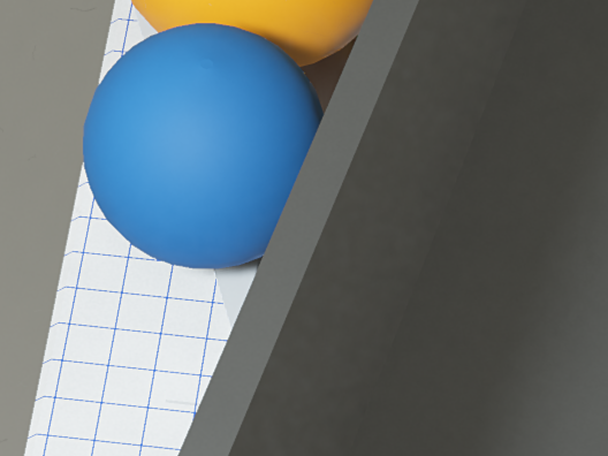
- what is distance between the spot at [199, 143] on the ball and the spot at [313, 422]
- 3.3 inches.
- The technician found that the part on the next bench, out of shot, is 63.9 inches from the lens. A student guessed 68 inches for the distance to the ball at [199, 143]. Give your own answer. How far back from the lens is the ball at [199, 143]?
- 32.4 inches.
